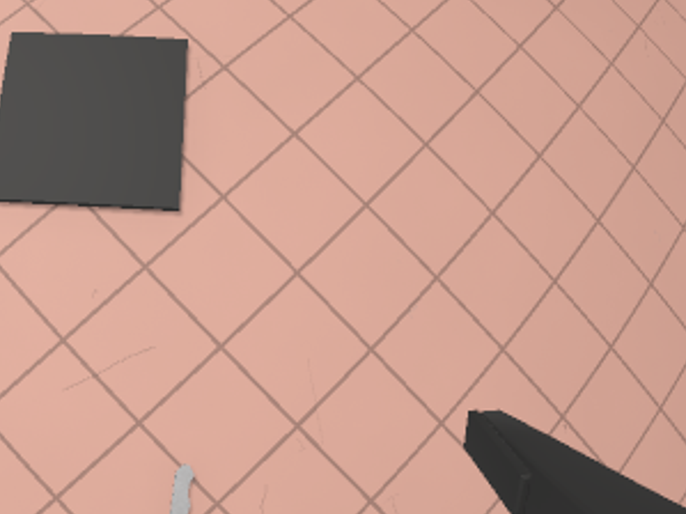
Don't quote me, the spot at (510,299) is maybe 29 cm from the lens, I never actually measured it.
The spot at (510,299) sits 25.5 cm from the camera.
